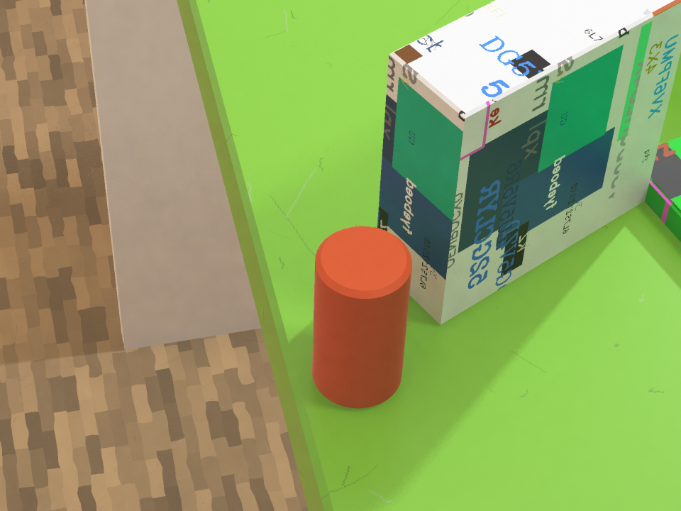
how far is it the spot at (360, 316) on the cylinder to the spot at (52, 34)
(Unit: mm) 1237 millimeters.
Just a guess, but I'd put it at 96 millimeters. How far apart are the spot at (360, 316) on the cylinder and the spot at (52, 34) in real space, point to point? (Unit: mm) 1237 millimeters.
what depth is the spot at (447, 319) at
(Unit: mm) 457 millimeters.
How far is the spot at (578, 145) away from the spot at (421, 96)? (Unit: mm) 56 millimeters.
